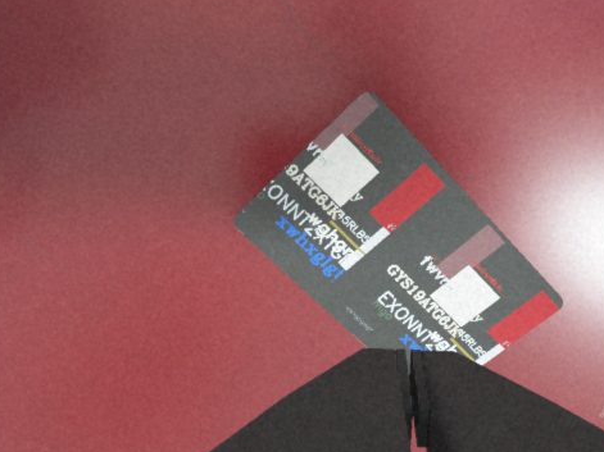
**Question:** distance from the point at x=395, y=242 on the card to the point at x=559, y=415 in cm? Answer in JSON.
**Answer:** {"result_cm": 7.5}

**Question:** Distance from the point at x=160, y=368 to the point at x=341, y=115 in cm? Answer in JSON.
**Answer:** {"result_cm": 10}

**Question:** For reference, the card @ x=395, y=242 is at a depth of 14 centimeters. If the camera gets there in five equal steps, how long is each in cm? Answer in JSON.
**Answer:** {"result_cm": 2.8}

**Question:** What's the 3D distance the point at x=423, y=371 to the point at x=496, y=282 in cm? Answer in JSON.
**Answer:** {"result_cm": 5.6}

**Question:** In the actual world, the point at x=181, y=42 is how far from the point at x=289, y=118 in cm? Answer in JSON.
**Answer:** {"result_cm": 3.1}

